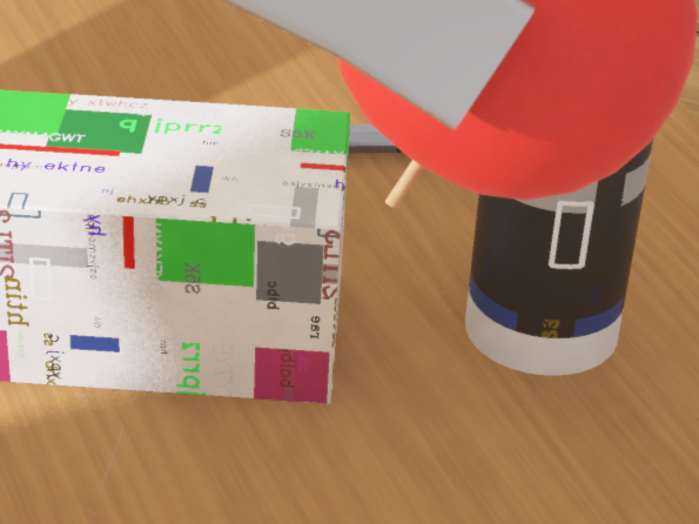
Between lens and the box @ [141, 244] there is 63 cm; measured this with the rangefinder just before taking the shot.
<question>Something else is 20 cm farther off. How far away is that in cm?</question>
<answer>83 cm</answer>
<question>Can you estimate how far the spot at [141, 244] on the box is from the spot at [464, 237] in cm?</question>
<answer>~18.5 cm</answer>
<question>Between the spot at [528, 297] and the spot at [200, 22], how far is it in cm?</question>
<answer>~32.1 cm</answer>
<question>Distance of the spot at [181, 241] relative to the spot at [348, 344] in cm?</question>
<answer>~10.1 cm</answer>
